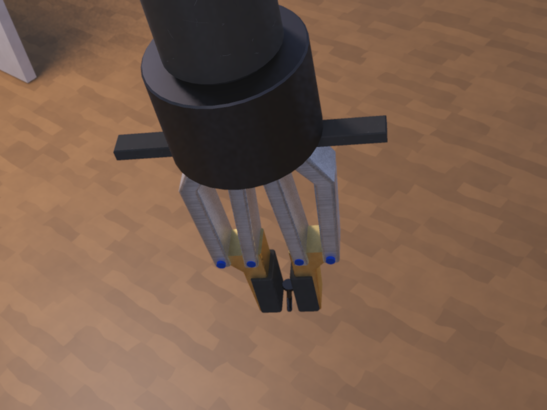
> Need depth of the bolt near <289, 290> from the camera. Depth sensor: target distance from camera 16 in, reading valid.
That's 16 in.
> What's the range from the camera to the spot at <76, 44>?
The camera is 87.9 in from the spot at <76, 44>.
